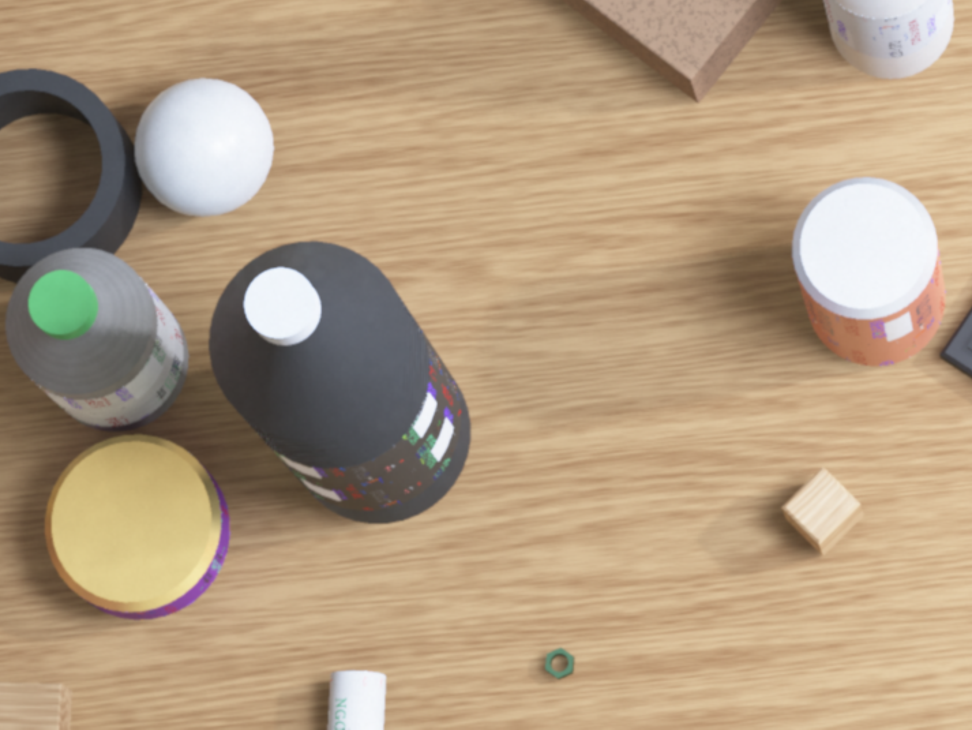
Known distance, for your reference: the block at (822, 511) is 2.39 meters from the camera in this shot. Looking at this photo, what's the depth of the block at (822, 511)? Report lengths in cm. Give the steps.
Distance = 239.0 cm (as stated)
There's nothing to calculate: the depth is 239.0 cm.
